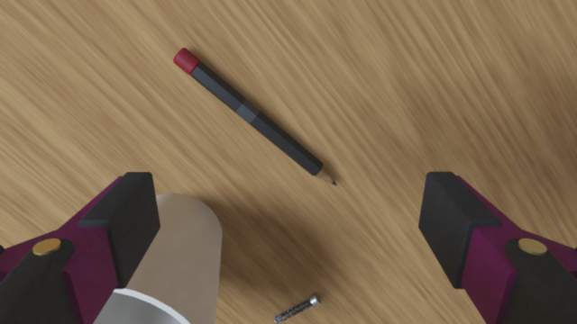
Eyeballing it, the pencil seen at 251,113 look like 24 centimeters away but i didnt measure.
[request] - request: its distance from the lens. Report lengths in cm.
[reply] approximately 21 centimeters
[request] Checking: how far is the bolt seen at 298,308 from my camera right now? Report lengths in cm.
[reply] approximately 27 centimeters
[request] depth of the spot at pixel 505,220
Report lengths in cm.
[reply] approximately 8.4 centimeters
